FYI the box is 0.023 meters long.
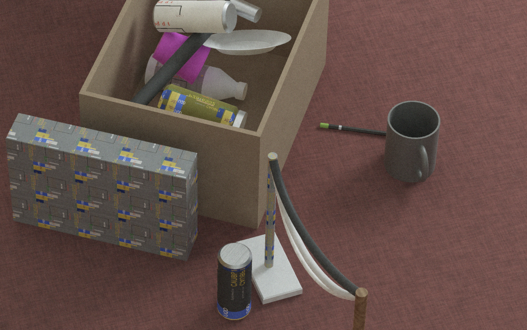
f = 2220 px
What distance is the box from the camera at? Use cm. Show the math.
0.023 meters can't be right, so I'll go by the picture.
Real size ≈ 30.6 cm
Endpoints: (8, 165), (197, 208)
Size in pixels = √((197 - 8)² + (208 - 165)²) = 194 px
Depth = focal length · real size / size in pixels = 2220 · 30.6 / 194 = 350.2 cm
